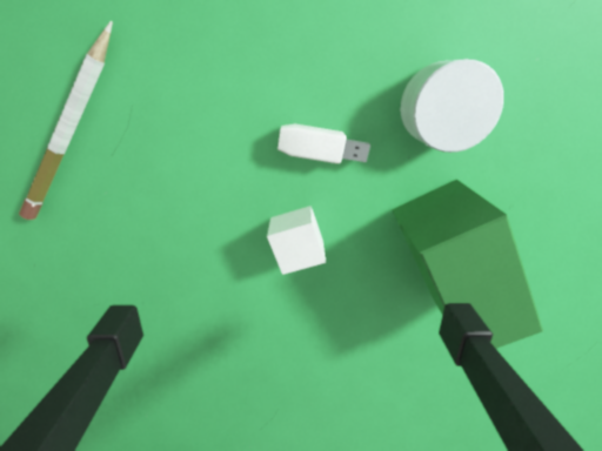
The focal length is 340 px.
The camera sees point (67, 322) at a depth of 0.208 metres.
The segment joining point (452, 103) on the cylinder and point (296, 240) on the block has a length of 0.086 metres.
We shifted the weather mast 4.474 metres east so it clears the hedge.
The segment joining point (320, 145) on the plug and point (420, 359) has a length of 0.156 metres.
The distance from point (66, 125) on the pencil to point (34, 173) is 0.037 metres.
